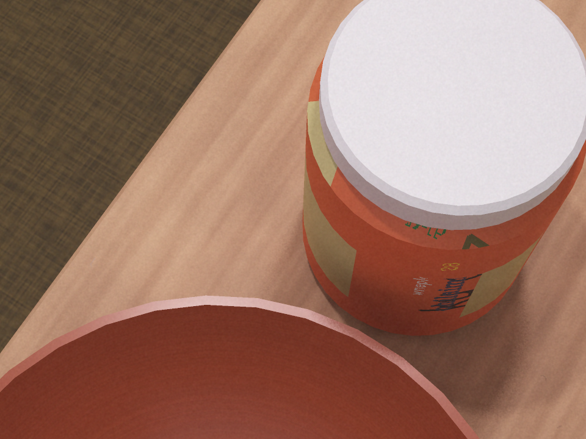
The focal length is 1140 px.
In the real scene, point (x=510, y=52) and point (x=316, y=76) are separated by 56 millimeters, point to point.
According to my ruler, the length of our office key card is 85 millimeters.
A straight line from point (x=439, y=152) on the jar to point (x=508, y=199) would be 22 millimeters long.
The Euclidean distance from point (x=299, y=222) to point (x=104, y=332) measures 98 millimeters.
